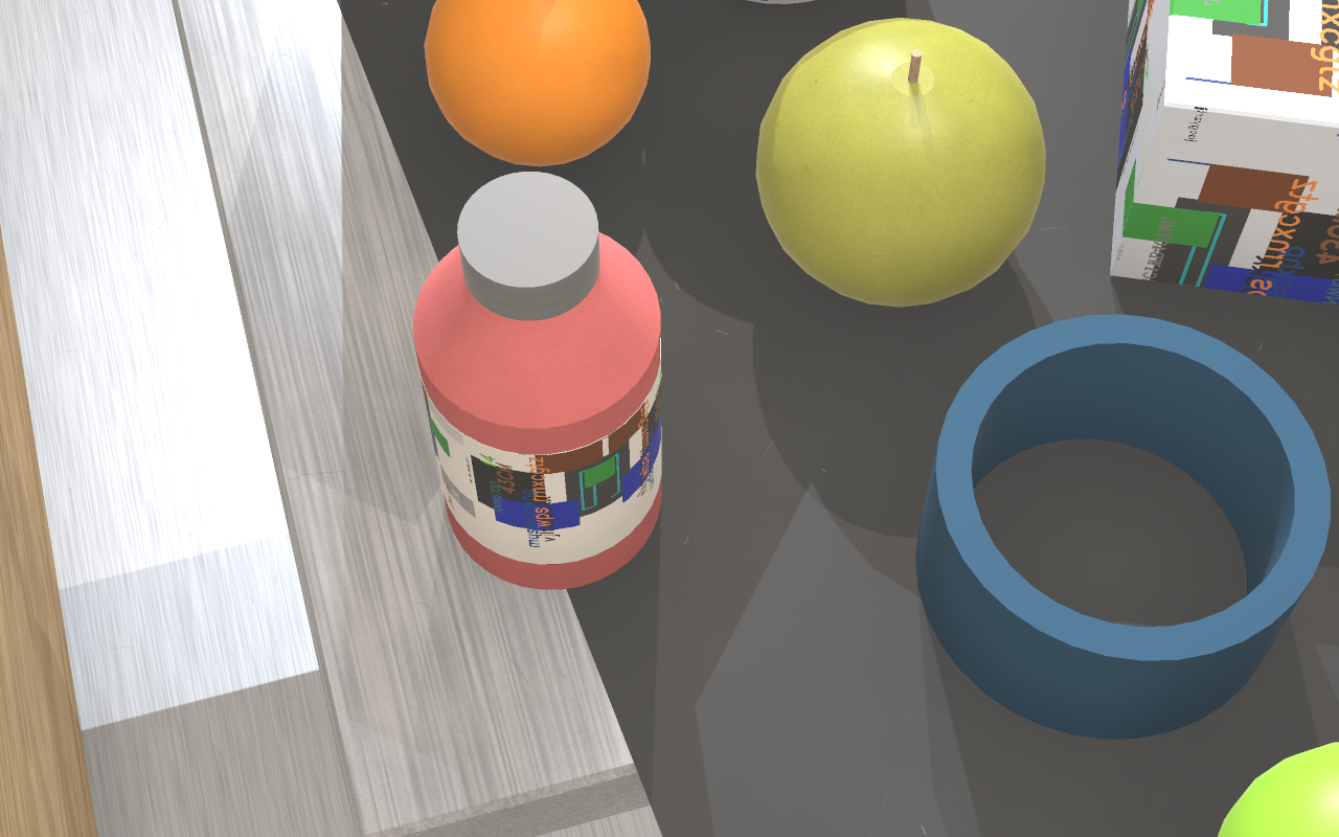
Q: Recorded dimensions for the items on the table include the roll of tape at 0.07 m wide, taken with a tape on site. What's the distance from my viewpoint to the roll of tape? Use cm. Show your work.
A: True size = 7.0 cm (from the question)
Endpoints: (940, 438), (1290, 613)
Size in pixels = √((1290 − 940)² + (613 − 438)²) = 391 px
Focal length ≈ 2160 px
Distance from the camera = focal length × true size / size in pixels = 2160 × 7.0 / 391 = 38.7 cm
